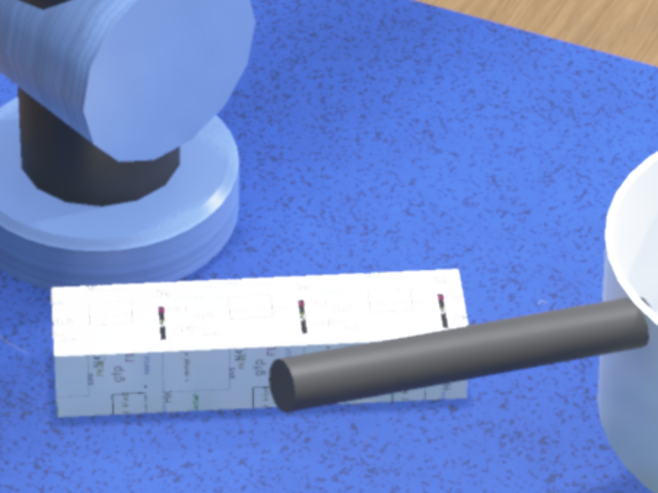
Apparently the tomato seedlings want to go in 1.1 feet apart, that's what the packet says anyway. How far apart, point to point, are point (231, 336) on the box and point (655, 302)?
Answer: About 0.7 feet
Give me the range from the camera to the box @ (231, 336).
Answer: About 5.1 feet
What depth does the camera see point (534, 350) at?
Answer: About 4.8 feet
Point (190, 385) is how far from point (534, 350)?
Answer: About 0.6 feet
